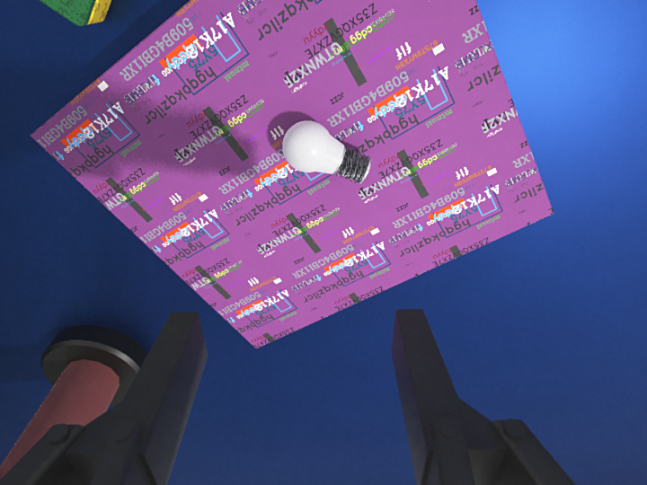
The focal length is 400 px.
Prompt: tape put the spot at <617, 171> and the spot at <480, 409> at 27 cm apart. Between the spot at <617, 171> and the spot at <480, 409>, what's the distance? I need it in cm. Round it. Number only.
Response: 27

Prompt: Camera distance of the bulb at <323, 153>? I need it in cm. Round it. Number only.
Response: 21

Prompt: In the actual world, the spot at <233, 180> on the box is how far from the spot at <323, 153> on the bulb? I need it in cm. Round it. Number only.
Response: 7

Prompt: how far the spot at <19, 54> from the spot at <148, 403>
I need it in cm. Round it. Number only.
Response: 24

